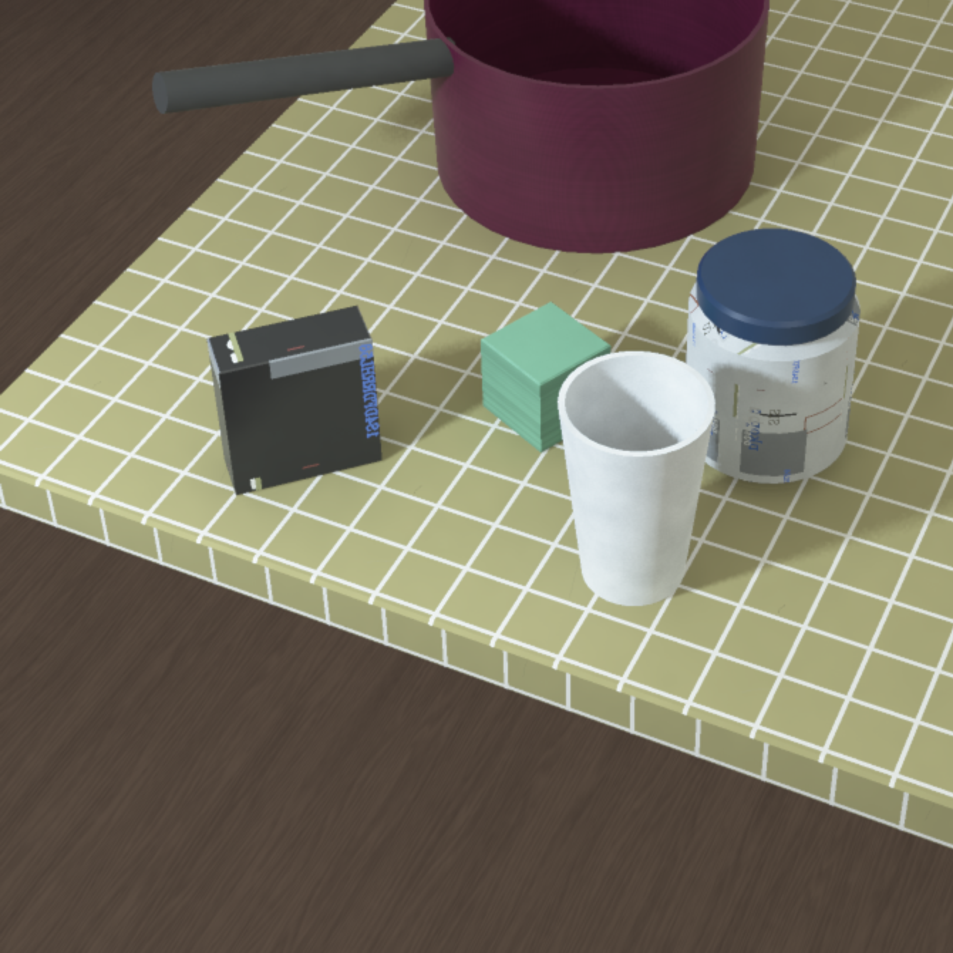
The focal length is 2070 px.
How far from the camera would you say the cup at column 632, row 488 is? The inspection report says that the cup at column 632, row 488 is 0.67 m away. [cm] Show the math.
Distance from the camera = 67.0 cm (from the question)
Answer: 67.0 cm
